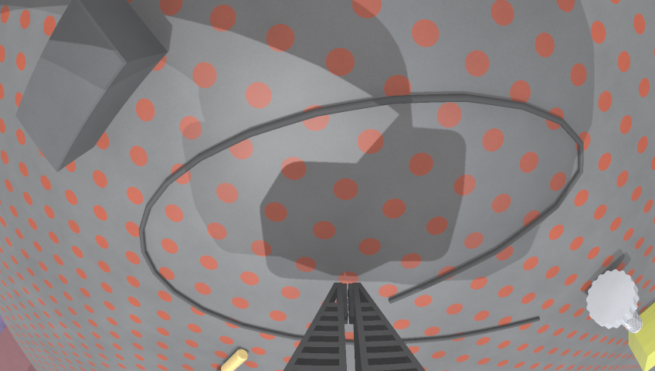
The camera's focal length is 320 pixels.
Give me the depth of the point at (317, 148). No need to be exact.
I'd say 5 inches.

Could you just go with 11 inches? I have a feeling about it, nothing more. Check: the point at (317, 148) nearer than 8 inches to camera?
yes

